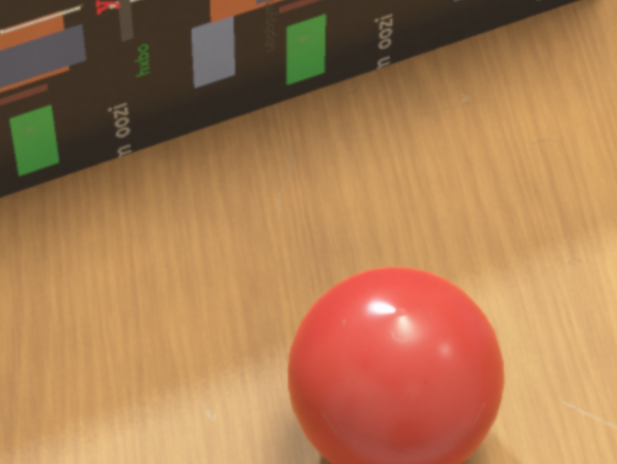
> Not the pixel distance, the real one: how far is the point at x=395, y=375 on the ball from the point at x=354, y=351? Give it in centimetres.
0.9 cm
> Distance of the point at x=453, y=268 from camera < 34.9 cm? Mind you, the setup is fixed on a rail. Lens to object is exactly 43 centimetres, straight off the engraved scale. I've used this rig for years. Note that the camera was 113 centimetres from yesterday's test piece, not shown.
Nope
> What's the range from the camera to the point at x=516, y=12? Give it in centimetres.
47.1 cm
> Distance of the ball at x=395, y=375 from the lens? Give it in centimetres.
36.6 cm
